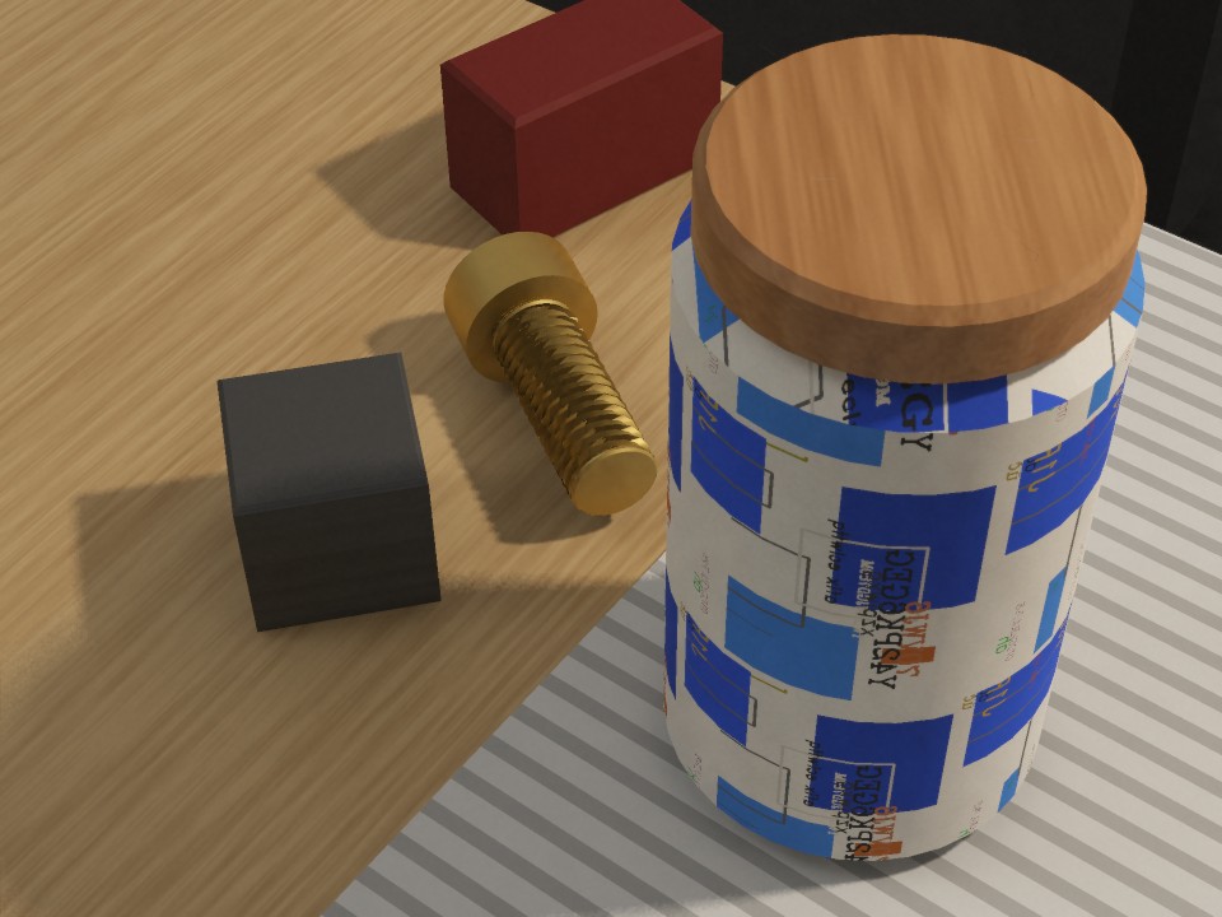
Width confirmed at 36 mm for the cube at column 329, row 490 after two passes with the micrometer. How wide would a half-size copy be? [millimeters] 18
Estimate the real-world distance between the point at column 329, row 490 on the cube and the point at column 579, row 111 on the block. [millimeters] 124
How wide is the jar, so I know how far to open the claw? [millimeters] 66
